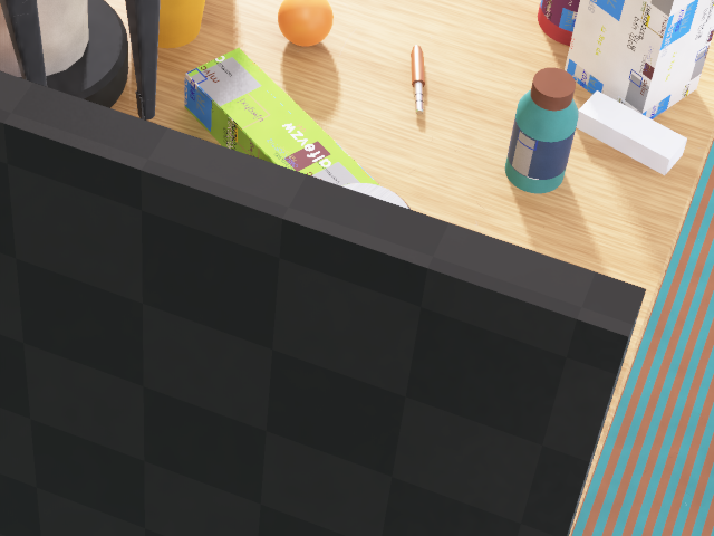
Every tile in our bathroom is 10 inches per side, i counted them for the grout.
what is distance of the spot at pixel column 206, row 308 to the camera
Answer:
24.5 inches
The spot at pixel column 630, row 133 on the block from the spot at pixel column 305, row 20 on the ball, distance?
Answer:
10.2 inches
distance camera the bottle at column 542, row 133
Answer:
52.4 inches
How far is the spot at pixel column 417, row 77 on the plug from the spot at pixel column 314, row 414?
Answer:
32.1 inches
